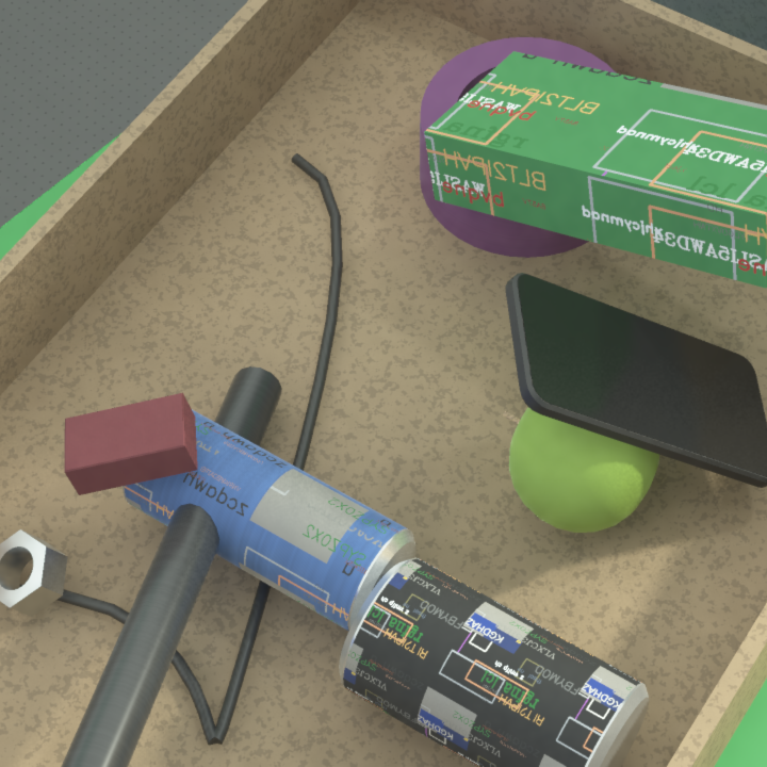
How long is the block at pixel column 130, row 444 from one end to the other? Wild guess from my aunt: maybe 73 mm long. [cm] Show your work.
Distance ≈ 89.6 cm
Edges: (65, 458), (195, 430)
Apparent span = √((195 − 65)² + (458 − 430)²) = 133 px
Focal length ≈ 2010 px
Real span = distance × apparent span / focal length = 89.6 × 133 / 2010 = 5.9 cm
